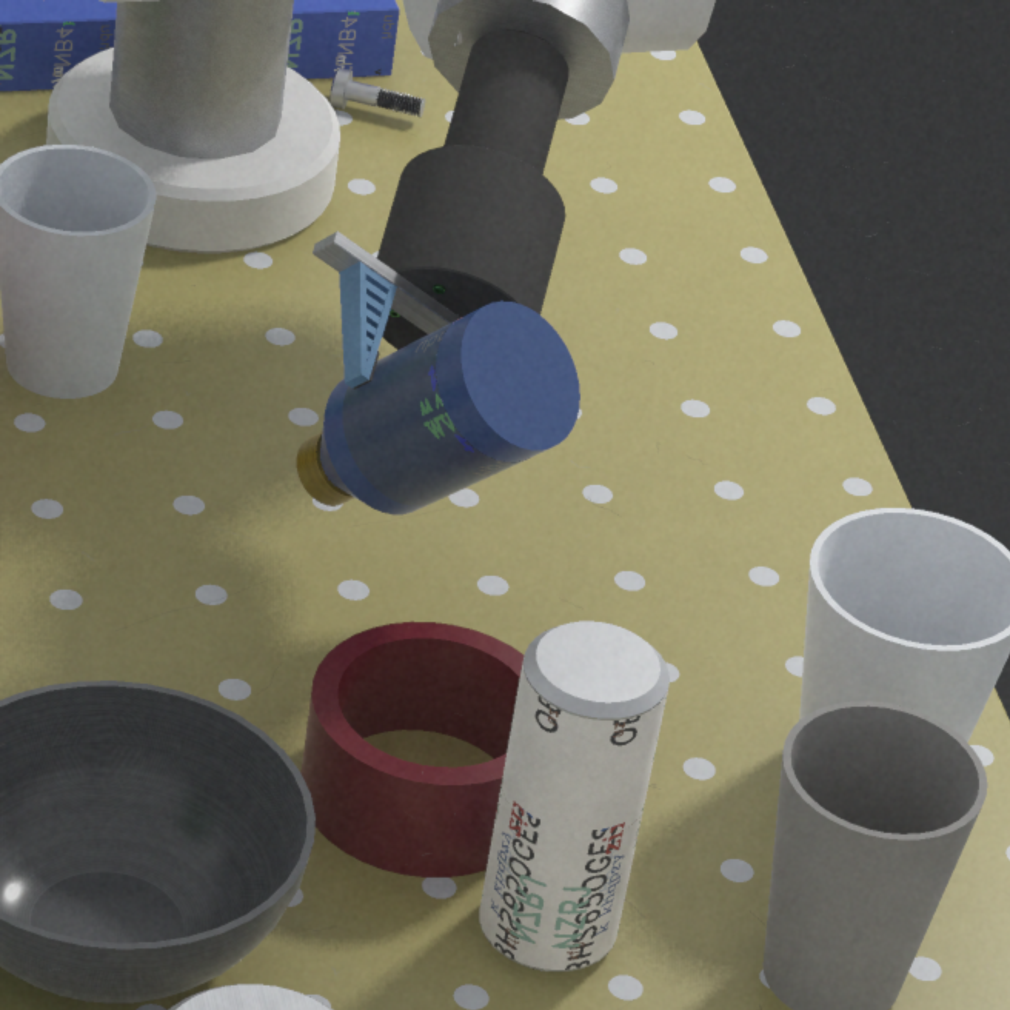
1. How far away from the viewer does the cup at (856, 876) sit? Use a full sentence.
The depth of the cup at (856, 876) is 1.4 m.
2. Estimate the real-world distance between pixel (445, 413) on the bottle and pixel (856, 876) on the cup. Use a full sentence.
The segment joining pixel (445, 413) on the bottle and pixel (856, 876) on the cup has a length of 0.24 m.
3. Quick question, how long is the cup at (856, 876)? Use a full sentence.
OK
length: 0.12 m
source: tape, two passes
The true length of the cup at (856, 876), not its pixel size, is 0.12 m.
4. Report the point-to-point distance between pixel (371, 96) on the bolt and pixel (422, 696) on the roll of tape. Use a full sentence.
Measured in 3D, the distance from pixel (371, 96) on the bolt to pixel (422, 696) on the roll of tape is 0.45 m.
